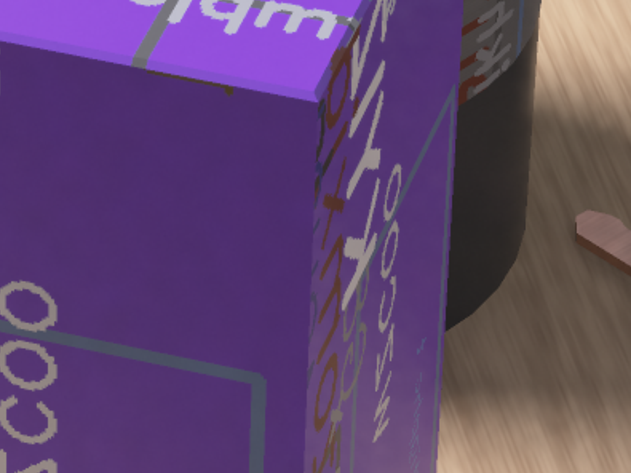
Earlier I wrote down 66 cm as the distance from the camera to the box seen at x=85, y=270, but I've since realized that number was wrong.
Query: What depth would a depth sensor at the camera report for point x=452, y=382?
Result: 76.7 cm, roughly.
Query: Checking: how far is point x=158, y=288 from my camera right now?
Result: 63 cm.
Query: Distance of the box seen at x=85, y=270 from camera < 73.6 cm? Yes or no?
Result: Yes
